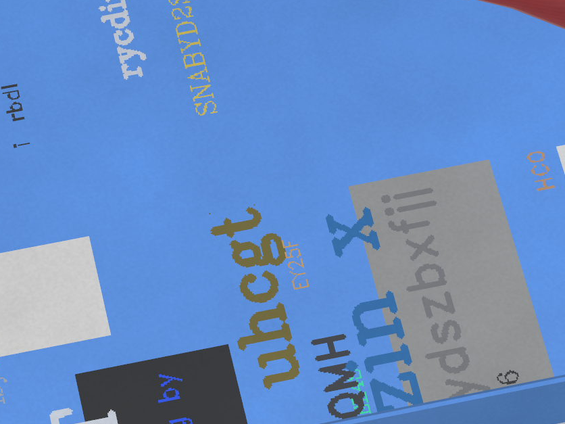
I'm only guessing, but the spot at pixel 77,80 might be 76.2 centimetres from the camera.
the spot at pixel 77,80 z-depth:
72.1 centimetres
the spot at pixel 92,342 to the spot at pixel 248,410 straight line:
3.6 centimetres
